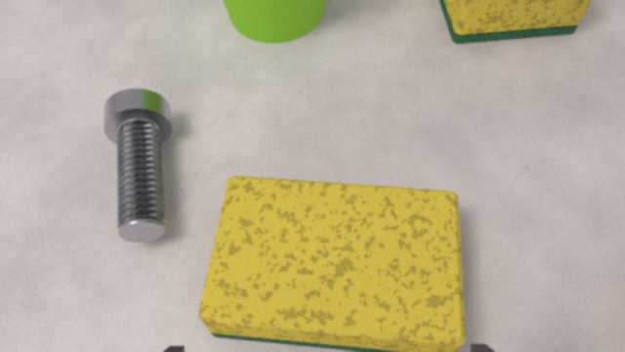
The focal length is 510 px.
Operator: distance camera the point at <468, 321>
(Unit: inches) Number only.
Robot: 8.2
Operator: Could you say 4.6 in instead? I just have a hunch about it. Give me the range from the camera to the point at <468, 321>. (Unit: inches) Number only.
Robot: 8.2
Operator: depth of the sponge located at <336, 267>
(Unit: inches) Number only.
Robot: 7.7
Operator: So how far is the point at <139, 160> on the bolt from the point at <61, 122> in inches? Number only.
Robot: 2.9
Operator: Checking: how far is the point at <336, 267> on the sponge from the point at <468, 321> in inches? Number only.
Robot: 2.4
